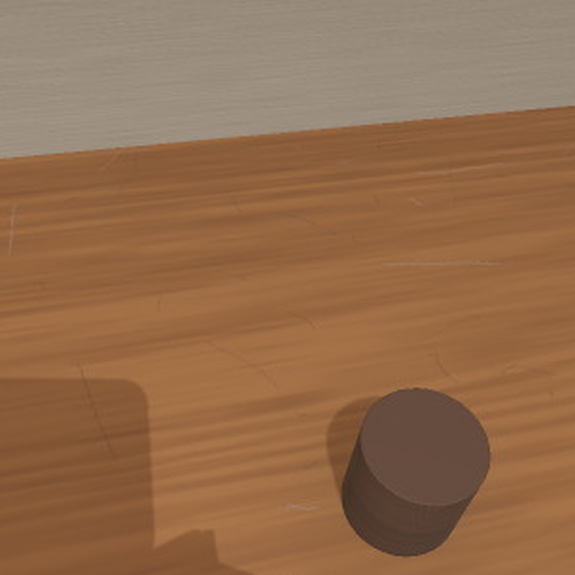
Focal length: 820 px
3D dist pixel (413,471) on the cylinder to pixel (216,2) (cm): 26.1
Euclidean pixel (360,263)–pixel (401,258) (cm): 1.6
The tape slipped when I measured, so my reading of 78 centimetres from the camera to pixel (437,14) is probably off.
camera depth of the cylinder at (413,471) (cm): 20.1
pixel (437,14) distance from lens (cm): 39.5
